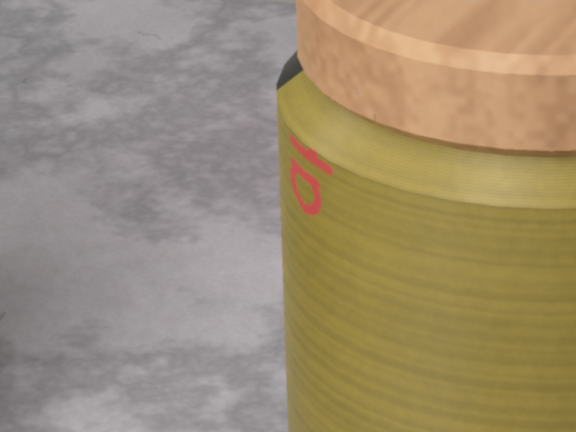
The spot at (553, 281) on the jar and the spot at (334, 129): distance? Looks like 38 mm.
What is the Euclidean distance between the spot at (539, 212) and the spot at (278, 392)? Roughly 149 mm.
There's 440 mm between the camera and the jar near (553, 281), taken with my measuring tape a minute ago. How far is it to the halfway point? Going by the figure you gave, it's 220 mm.
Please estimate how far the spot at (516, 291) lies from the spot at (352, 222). 26 mm
